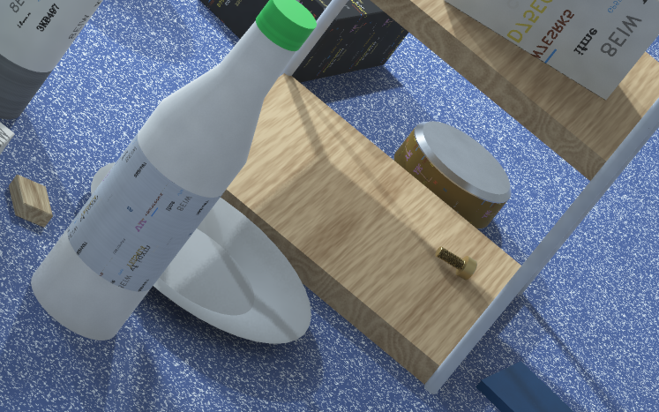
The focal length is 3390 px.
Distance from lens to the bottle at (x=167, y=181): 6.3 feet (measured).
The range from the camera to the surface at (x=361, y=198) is 7.6 feet.
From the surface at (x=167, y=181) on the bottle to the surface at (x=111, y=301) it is 0.3 feet.
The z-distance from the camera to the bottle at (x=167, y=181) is 6.3 feet.
